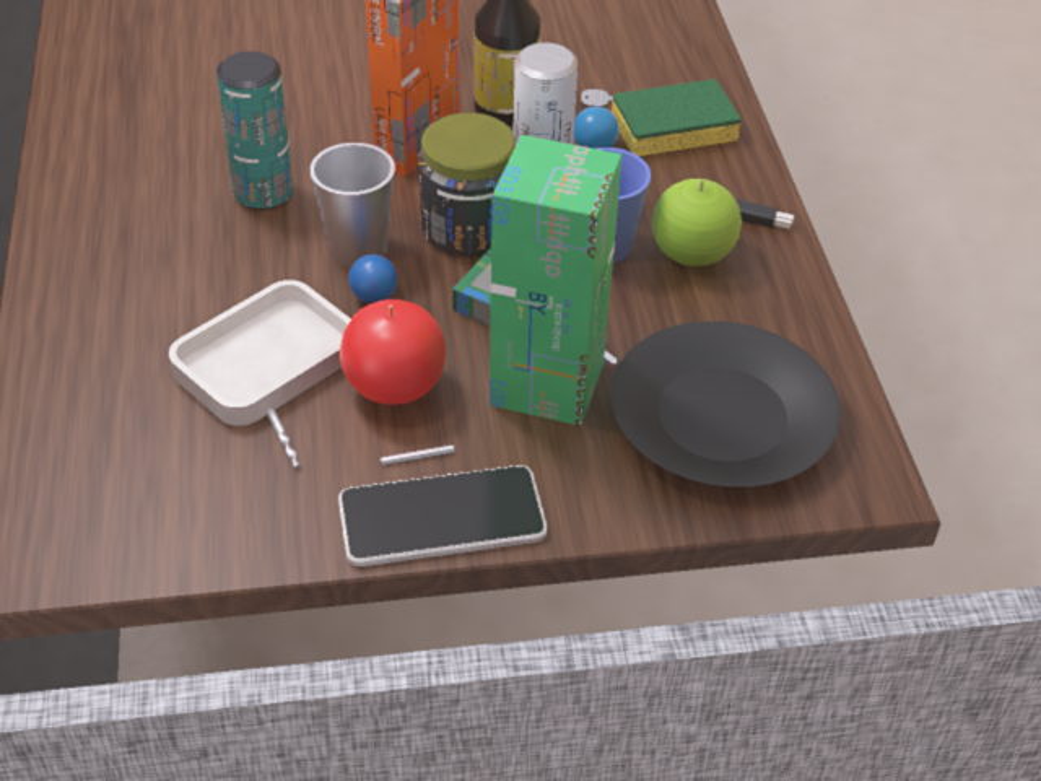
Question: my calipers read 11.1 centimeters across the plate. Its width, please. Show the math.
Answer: Real size ≈ 11.1 cm (your figure)
So the width is 11.1 cm.
